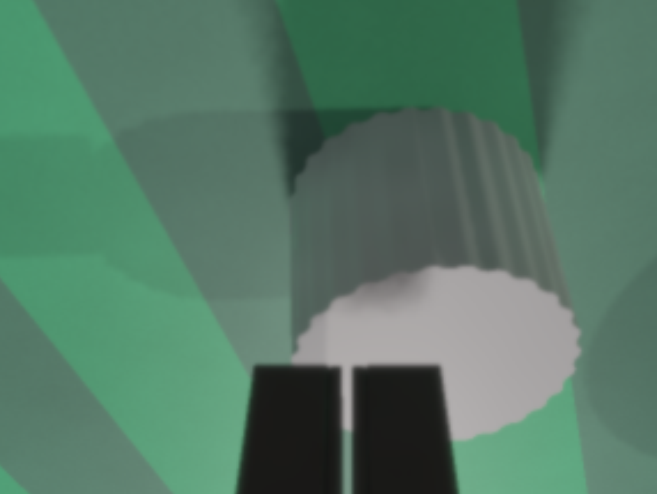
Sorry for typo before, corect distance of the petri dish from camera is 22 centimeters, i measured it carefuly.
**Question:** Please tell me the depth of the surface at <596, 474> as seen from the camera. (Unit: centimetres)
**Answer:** 19.6

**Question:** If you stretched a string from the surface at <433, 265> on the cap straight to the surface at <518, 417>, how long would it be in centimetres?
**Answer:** 3.3

